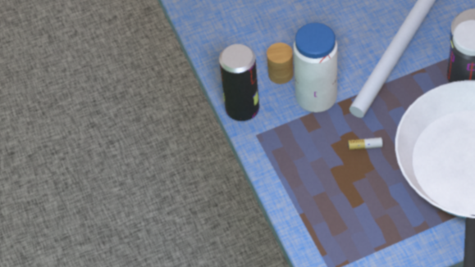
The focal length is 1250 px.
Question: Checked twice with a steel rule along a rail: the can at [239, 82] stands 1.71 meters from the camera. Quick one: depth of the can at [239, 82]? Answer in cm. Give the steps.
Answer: Distance = 171.0 cm, as given
No estimate is needed, so the answer is 171.0 cm.
